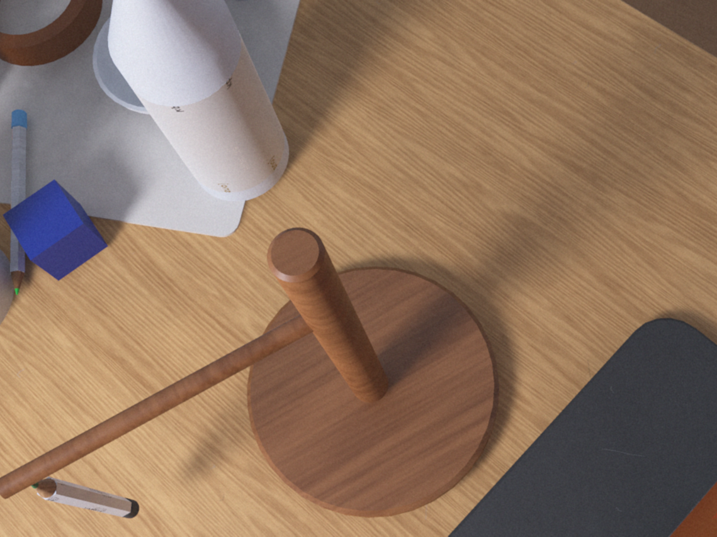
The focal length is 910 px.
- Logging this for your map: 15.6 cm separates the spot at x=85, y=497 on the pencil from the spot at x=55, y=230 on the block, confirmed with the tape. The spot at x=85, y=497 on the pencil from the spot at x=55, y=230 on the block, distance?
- 15.6 cm.
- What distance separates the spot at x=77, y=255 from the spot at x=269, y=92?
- 13.8 cm.
